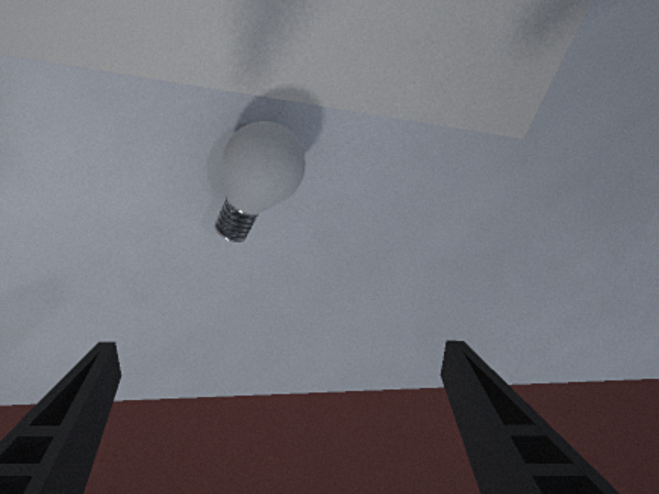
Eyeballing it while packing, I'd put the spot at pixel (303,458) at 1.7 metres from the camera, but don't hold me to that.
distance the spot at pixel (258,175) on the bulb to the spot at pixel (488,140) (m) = 0.104
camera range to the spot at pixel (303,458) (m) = 1.923
